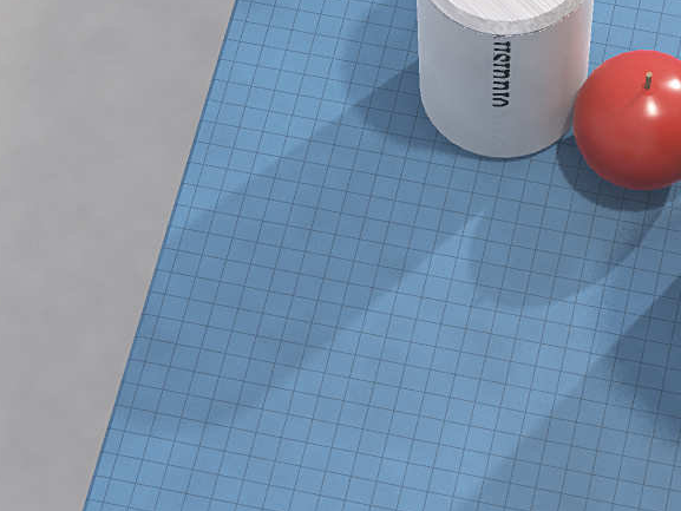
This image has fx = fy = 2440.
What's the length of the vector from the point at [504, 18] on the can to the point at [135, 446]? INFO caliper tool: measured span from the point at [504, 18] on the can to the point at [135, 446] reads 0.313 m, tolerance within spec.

0.313 m

